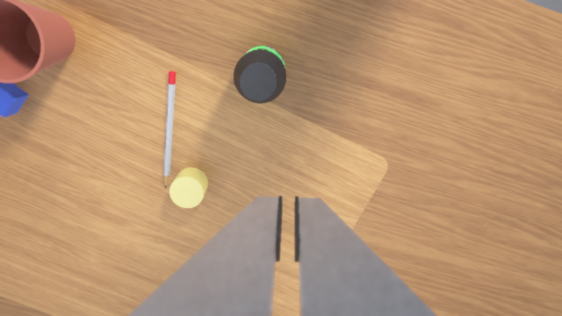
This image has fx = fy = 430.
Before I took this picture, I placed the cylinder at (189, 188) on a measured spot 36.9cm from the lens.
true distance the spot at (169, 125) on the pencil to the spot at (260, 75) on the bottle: 13.1cm
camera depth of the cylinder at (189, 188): 36.9cm
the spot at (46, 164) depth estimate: 38.8cm
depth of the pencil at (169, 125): 37.2cm
